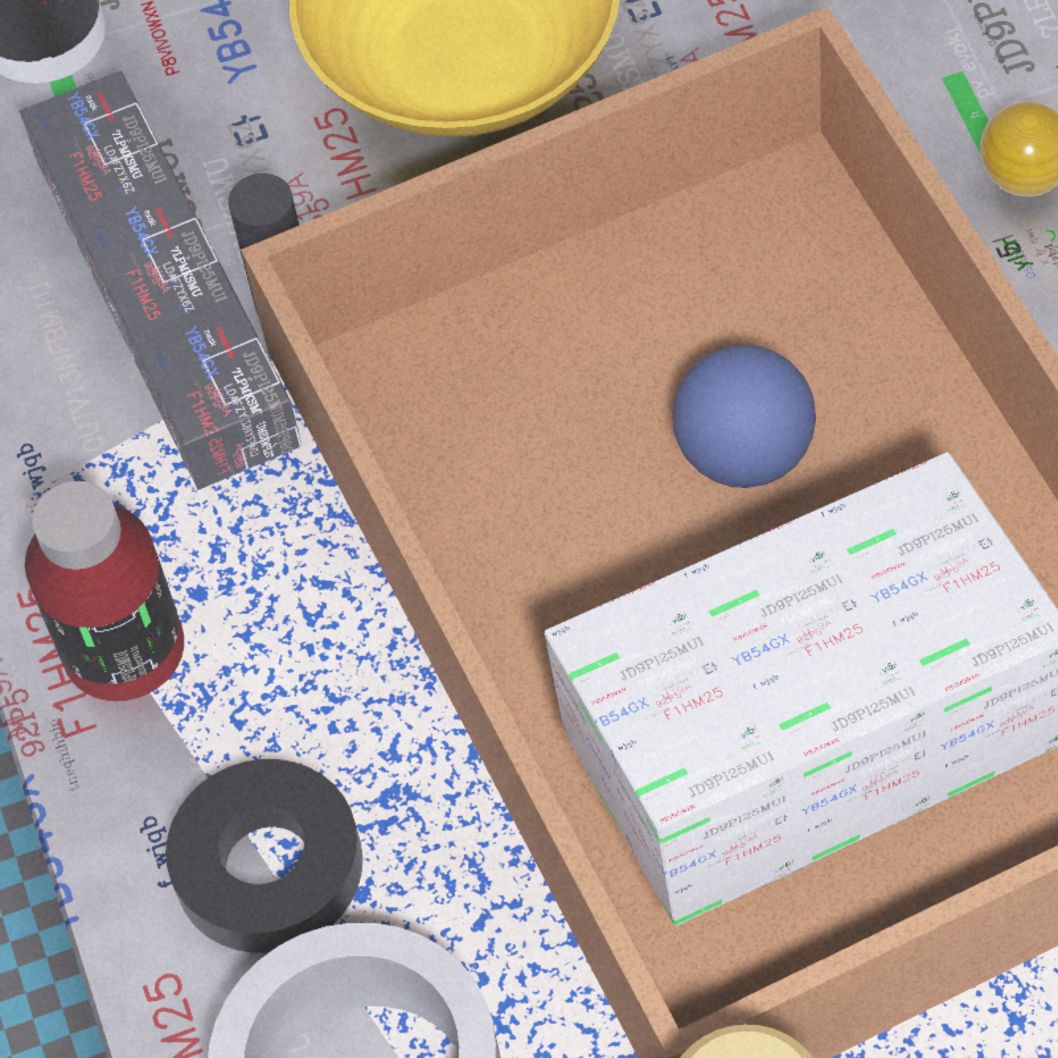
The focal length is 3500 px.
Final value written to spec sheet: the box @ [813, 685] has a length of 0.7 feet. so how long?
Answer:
0.7 feet
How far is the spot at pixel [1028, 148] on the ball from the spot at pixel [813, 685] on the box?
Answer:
1.3 feet
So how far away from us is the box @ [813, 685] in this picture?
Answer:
4.9 feet
